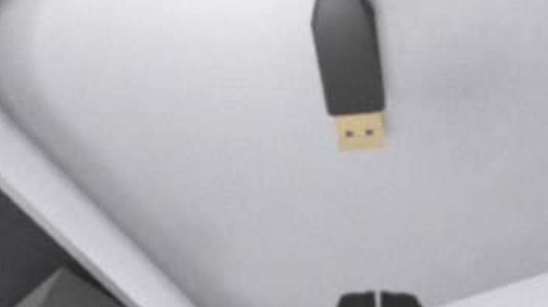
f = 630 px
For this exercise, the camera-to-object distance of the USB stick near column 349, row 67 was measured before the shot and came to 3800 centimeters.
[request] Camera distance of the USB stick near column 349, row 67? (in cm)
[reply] I think there's been a mix-up: it looks like 15.1 centimeters, not 3800 centimeters.
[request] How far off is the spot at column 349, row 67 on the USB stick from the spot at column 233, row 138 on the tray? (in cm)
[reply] About 4.3 centimeters apart.
